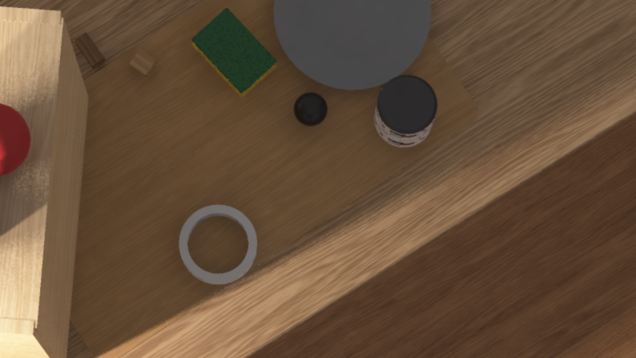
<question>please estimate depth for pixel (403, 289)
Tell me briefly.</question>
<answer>4.66 meters.</answer>
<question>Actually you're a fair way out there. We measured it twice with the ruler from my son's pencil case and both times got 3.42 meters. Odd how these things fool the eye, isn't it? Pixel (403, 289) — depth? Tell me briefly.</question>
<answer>Using the given value, 3.42 meters.</answer>
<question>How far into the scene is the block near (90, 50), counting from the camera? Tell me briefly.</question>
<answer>Depth: 2.86 meters.</answer>
